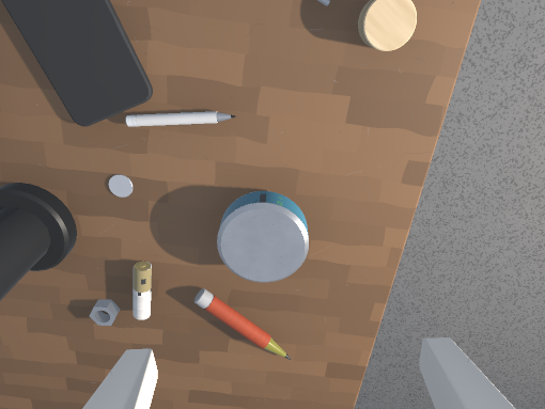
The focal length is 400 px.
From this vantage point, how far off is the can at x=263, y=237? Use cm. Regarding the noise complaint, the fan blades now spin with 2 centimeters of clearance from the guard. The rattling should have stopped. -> 36 centimeters.
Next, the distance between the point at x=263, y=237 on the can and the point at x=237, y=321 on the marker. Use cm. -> 12.1 centimeters.
